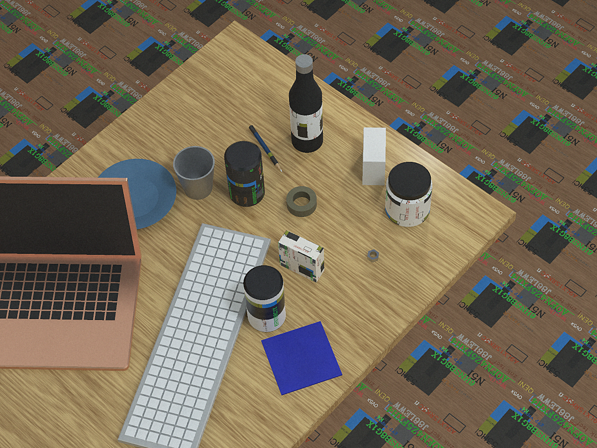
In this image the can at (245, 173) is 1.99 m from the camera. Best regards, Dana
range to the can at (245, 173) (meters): 1.99
